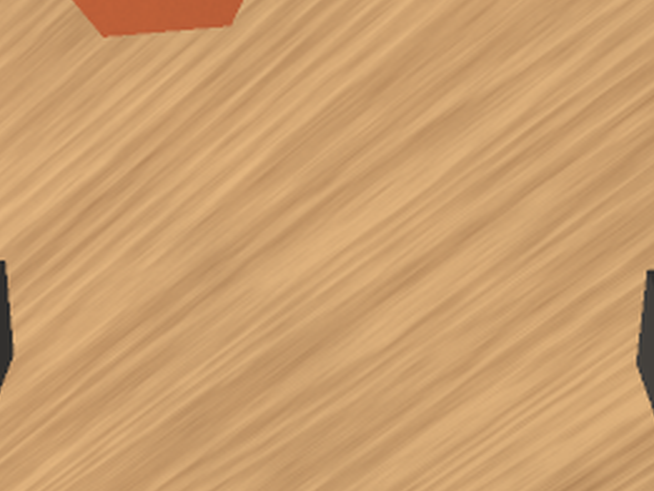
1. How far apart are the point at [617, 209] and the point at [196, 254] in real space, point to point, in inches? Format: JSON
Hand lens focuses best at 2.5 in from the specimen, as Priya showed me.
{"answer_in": 2.8}
